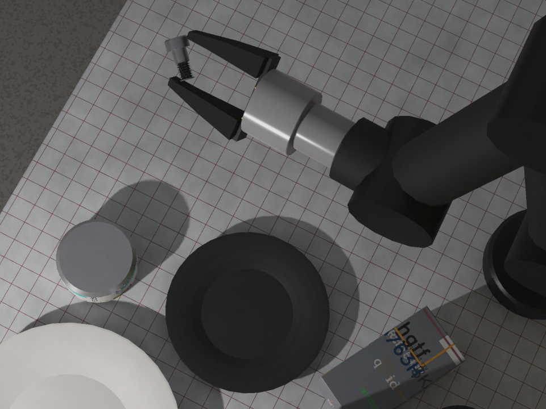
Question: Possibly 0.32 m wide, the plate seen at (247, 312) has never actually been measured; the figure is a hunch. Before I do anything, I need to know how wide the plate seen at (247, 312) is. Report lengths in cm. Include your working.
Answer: Distance from the camera ≈ 129.3 cm
Edge pixels: (165, 312), (329, 312)
Apparent span = 329 − 165 = 164 px
Focal length ≈ 1230 px
True span = distance from the camera × apparent span / focal length = 129.3 × 164 / 1230 = 17.2 cm
